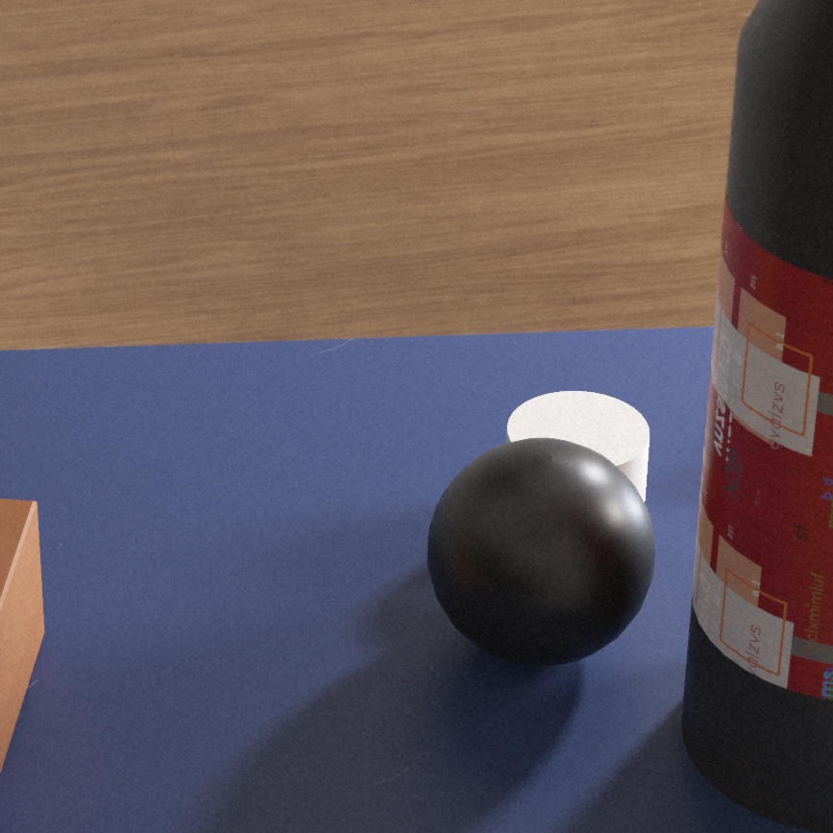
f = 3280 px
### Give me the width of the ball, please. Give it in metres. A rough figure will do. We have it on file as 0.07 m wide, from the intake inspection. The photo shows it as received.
0.07 m

